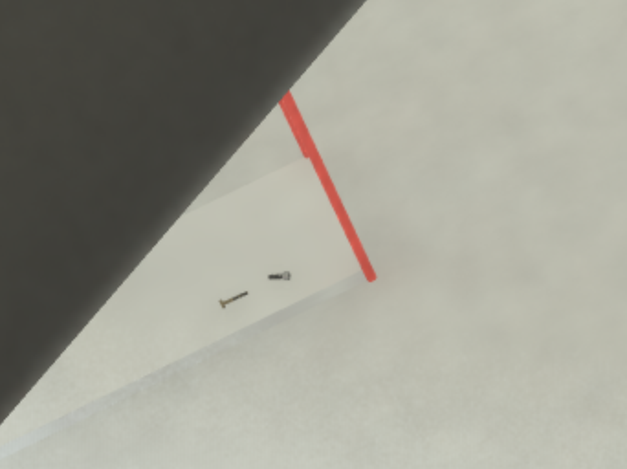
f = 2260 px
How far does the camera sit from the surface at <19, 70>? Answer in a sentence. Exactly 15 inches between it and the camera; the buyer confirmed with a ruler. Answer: The depth of the surface at <19, 70> is 15 inches.
